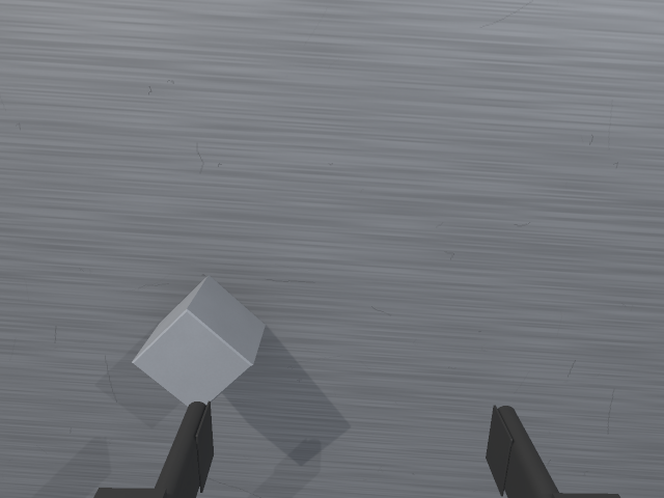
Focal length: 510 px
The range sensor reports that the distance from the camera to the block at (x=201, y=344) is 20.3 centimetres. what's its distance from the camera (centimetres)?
20.3 centimetres
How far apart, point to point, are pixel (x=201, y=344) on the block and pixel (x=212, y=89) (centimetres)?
10.1 centimetres
